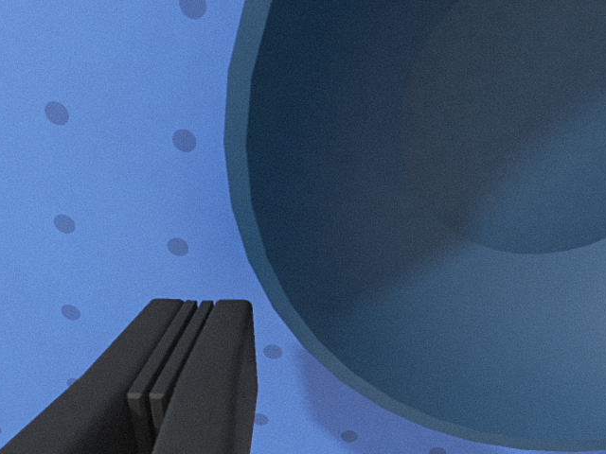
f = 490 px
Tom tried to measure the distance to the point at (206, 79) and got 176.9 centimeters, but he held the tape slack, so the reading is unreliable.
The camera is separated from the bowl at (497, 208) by 9.5 centimeters.
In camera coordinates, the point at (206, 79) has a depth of 9.4 centimeters.
